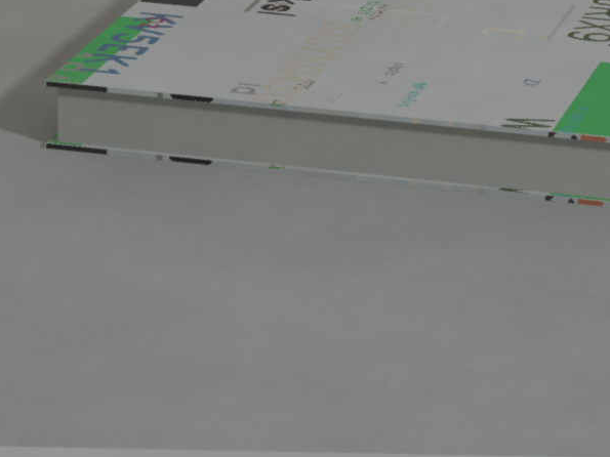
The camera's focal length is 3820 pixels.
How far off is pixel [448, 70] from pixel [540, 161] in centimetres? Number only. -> 3.9
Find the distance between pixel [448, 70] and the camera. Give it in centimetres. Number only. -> 71.4
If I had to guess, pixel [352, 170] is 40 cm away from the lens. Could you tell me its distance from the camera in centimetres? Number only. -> 69.3
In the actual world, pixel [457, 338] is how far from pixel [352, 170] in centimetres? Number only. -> 8.3
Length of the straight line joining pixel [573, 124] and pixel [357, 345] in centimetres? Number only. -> 8.9
